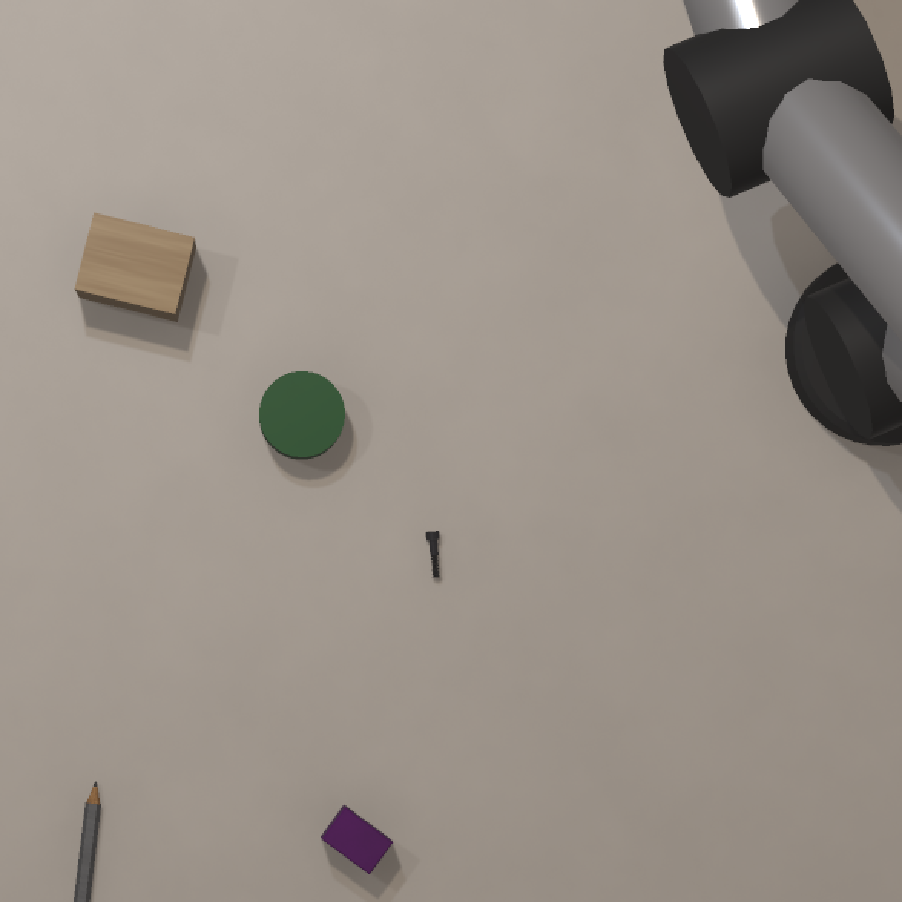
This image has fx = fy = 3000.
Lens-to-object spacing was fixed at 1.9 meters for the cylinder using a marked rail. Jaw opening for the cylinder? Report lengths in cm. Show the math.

Depth = 190.0 cm (your figure)
Edge pixels: (260, 415), (344, 415)
Size in the image = 344 - 260 = 84 px
Actual size = depth × size in the image / focal length = 190.0 × 84 / 3000 = 5.3 cm
